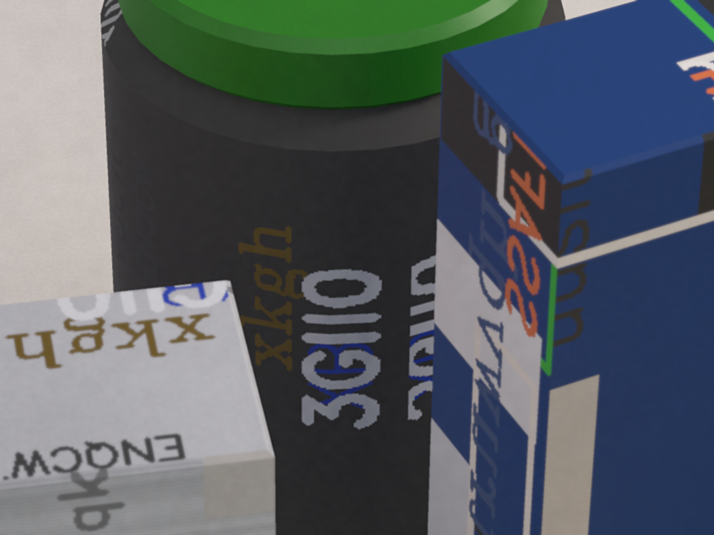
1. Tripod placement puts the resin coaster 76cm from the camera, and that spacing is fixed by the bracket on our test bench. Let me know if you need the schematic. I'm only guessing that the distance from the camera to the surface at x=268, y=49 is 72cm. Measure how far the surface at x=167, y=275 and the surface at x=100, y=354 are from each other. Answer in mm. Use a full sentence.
As the crow flies, the surface at x=167, y=275 to the surface at x=100, y=354 is 171 mm.
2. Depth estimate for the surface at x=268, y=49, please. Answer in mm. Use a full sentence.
Along the camera's viewing axis, the surface at x=268, y=49 is 558 mm out.
